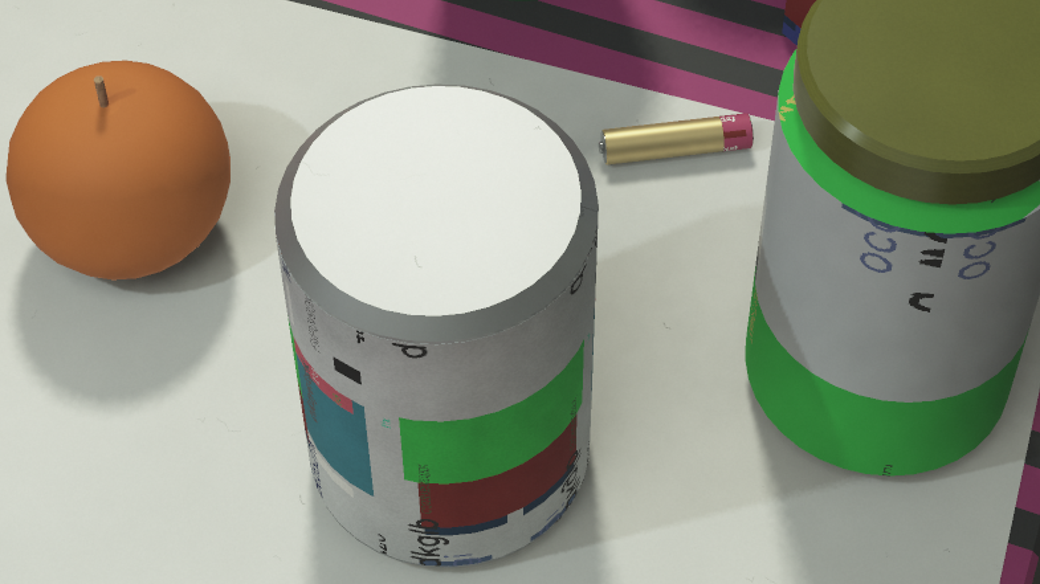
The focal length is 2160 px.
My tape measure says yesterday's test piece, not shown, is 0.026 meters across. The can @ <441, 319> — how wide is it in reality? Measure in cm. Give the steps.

Distance from the camera ≈ 49.9 cm
Endpoints: (289, 326), (594, 326)
Span in pixels = 594 - 289 = 305 px
Real span = distance from the camera · span in pixels / focal length = 49.9 · 305 / 2160 = 7.0 cm
